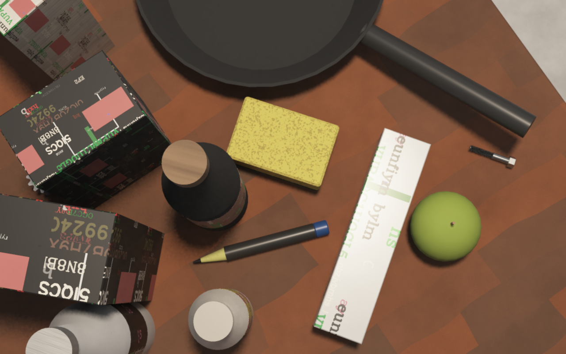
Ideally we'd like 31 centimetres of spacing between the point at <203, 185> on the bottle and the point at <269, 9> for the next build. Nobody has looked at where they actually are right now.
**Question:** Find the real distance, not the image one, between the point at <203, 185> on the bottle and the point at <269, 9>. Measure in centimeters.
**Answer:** As the crow flies, the point at <203, 185> on the bottle to the point at <269, 9> is 27.9 centimetres.

